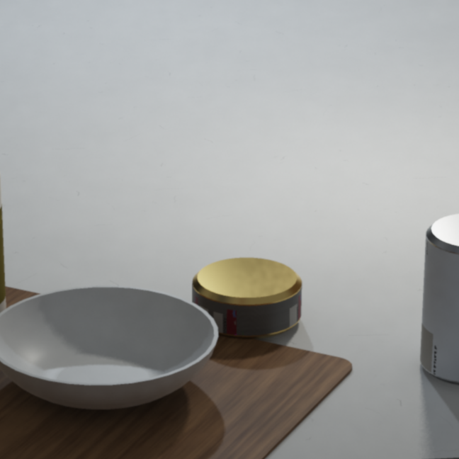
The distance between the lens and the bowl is 1.69 m.
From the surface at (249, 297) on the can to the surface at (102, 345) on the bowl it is 0.12 m.
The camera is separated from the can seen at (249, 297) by 1.69 m.
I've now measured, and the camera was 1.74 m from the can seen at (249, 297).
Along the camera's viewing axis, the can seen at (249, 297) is 1.74 m out.
